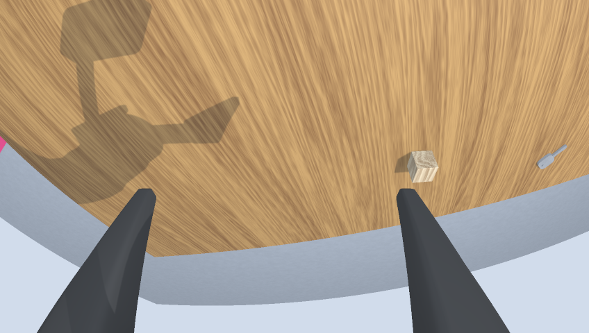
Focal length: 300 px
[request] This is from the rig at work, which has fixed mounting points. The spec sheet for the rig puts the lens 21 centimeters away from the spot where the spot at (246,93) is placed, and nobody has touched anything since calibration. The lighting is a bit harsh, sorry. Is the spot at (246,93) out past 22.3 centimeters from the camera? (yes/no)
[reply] no
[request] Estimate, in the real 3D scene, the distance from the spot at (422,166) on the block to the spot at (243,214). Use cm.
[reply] 20.7 centimeters
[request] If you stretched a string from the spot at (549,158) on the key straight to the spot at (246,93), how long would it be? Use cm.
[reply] 35.2 centimeters
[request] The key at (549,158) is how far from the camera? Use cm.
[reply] 26.7 centimeters
